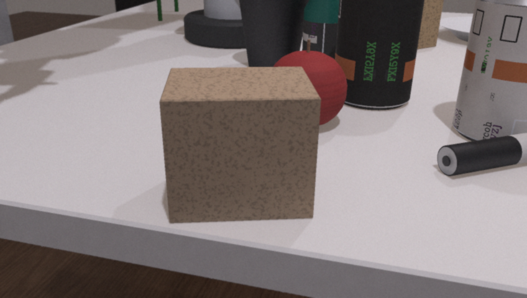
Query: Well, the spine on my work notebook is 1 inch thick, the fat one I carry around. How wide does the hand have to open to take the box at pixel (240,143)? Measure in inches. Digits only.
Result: 3.2
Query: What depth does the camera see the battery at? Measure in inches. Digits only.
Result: 12.5
